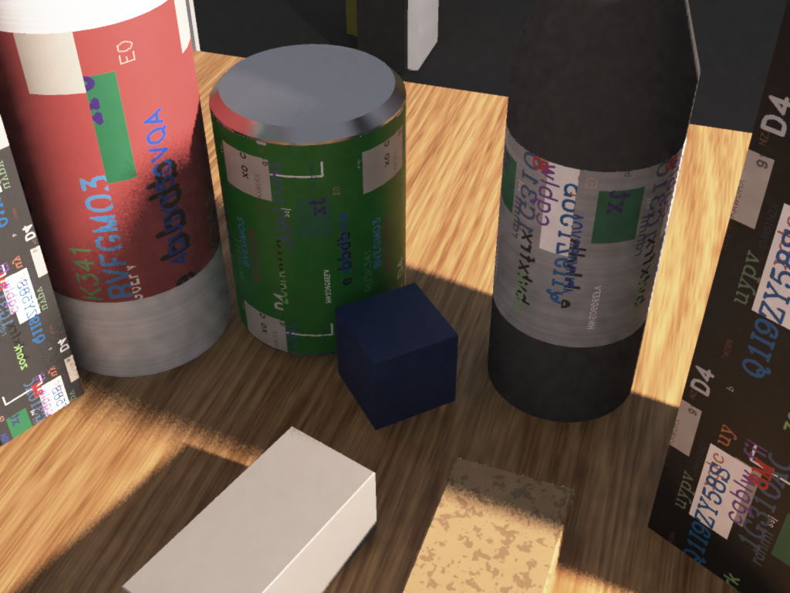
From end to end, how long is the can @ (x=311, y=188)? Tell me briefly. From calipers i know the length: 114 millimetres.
114 millimetres, going by the figure you gave.
